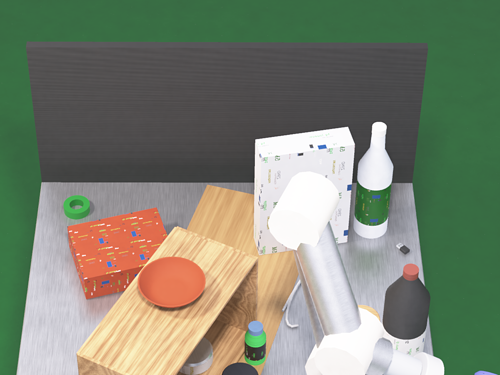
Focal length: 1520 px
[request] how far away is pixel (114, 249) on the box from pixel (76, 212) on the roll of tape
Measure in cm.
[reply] 19
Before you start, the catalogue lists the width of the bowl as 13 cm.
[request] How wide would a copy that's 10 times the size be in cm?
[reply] 130
